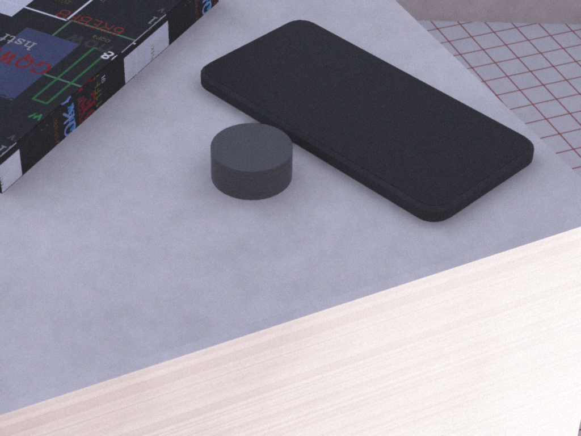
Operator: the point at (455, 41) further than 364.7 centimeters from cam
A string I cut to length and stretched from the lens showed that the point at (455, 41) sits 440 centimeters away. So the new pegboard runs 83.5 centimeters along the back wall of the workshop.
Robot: Yes.
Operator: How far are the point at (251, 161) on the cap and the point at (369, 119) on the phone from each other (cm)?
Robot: I get 8.8 centimeters.
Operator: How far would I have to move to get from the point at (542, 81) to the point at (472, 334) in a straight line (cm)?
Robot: It comes to 348.9 centimeters.
